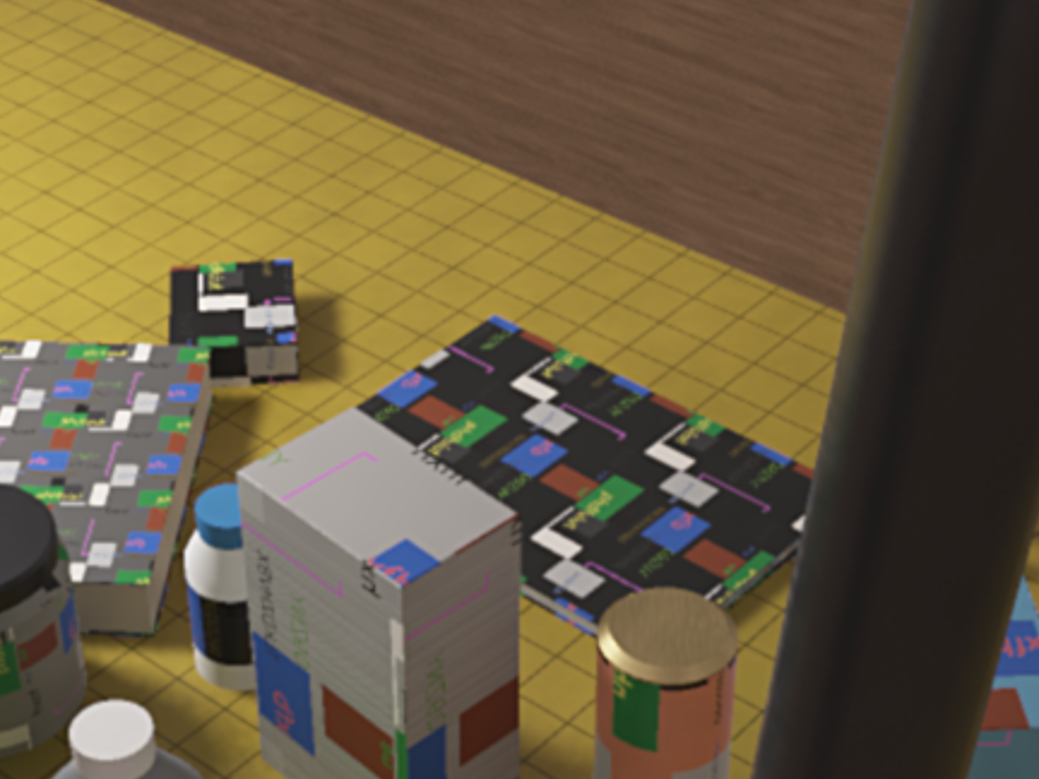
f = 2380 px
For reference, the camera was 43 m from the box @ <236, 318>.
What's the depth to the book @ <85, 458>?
1.166 m.

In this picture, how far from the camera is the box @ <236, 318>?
43 m can't be right. It looks like about 1.267 m.

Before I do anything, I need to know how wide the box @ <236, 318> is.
0.066 m.

